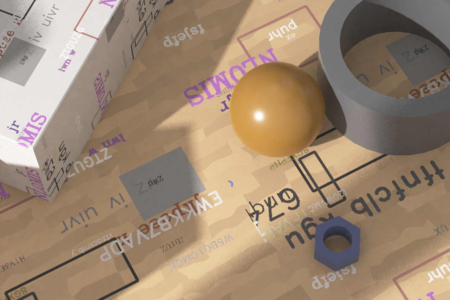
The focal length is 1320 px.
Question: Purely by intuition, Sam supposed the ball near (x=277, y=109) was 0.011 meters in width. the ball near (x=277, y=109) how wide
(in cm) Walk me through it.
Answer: Distance ≈ 76.6 cm
Endpoints: (229, 109), (324, 109)
Apparent span = 324 - 229 = 95 px
Physical span = distance * apparent span / focal length = 76.6 * 95 / 1320 = 5.5 cm
